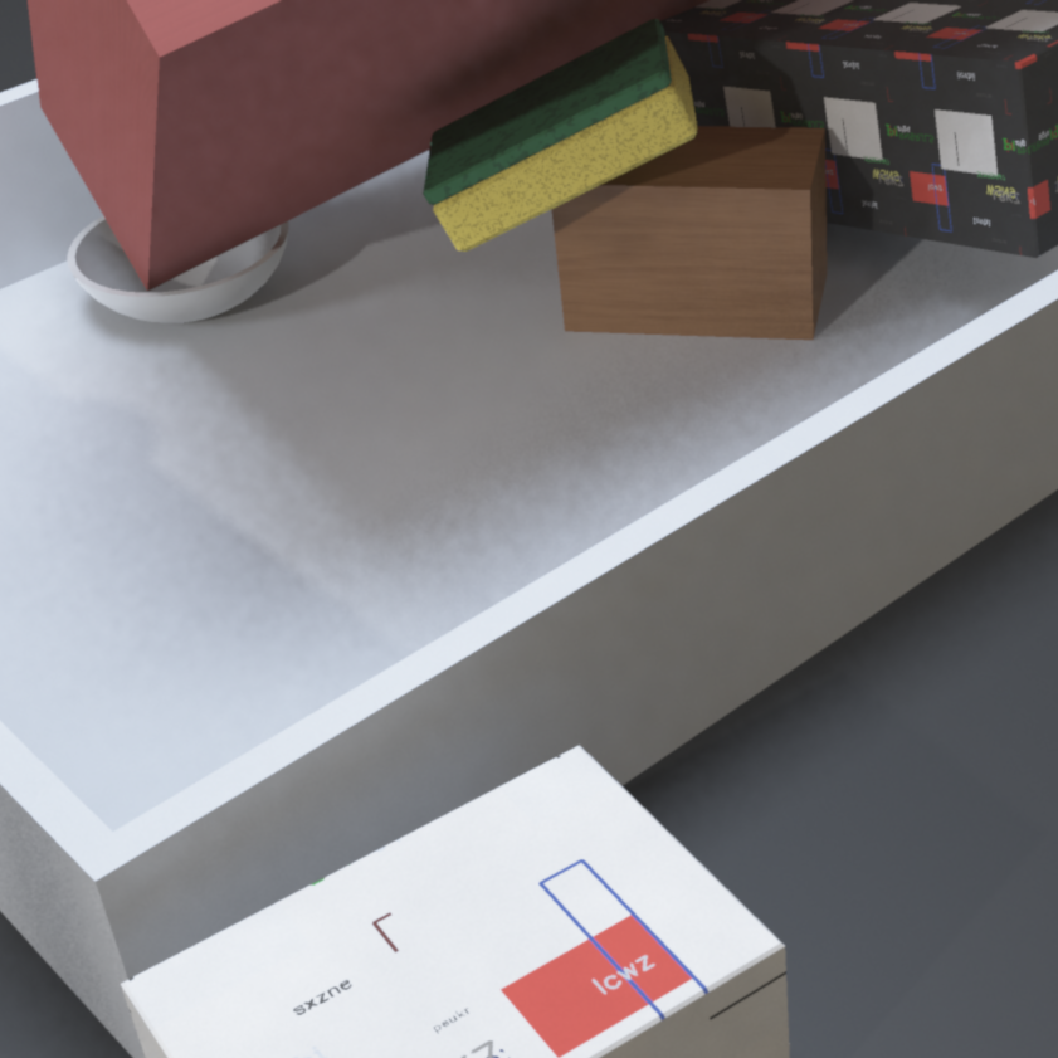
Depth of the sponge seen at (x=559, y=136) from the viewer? 68 cm.
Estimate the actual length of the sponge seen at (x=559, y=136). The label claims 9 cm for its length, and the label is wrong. 10 cm.
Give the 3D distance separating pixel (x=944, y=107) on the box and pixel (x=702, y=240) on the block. 10 cm.
